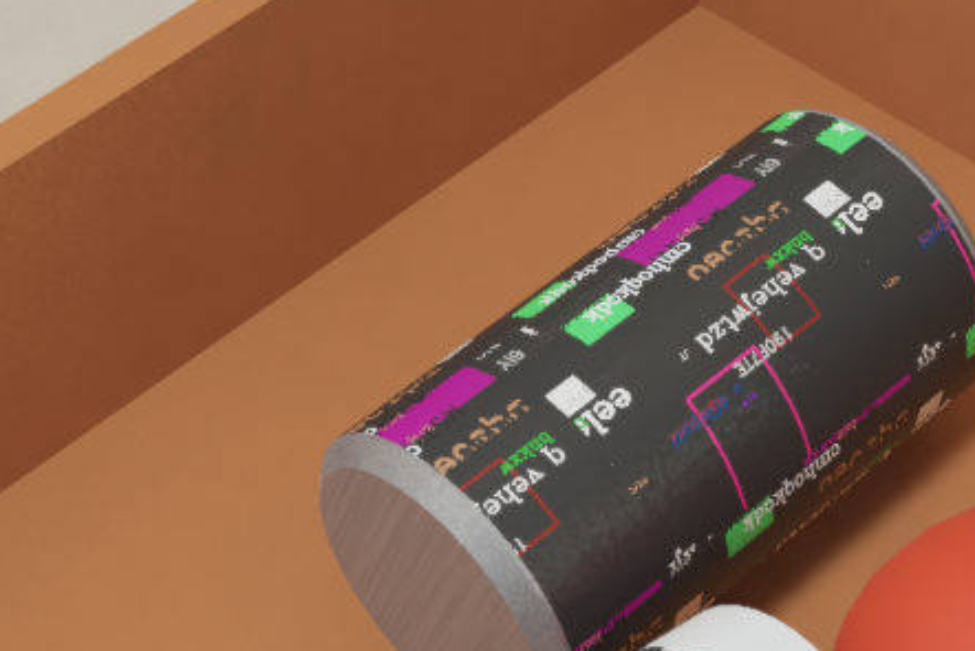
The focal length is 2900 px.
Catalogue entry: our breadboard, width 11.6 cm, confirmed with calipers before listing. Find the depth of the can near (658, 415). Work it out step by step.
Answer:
Real span ≈ 6.4 cm
Endpoints: (560, 272), (769, 555)
Span in the image = √((769 - 560)² + (555 - 272)²) = 352 px
Depth = focal length · real span / span in the image = 2900 · 6.4 / 352 = 52.7 cm
